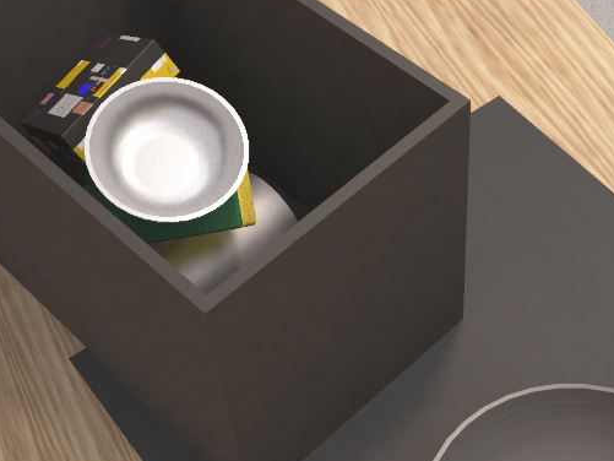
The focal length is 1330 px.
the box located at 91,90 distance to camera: 86.3 centimeters
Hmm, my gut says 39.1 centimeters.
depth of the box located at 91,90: 86.3 centimeters
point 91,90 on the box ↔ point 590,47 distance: 43 centimeters
